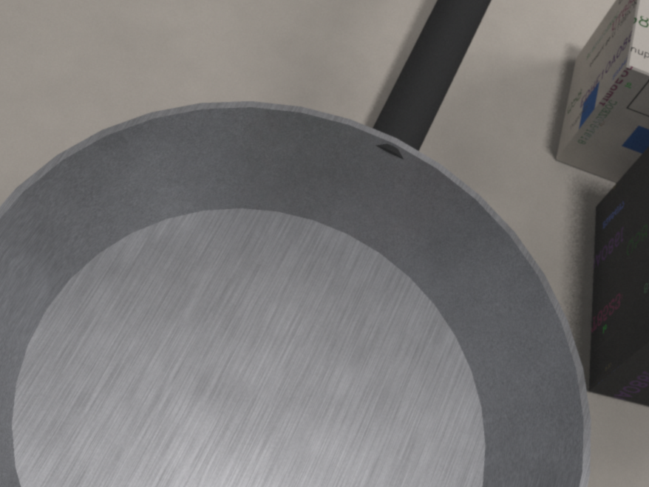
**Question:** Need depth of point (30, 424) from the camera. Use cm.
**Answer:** roughly 41.4 cm

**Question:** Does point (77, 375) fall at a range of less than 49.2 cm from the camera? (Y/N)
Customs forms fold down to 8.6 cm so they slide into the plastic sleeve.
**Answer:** Y

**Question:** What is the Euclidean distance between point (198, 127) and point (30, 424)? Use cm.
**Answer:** roughly 13.3 cm

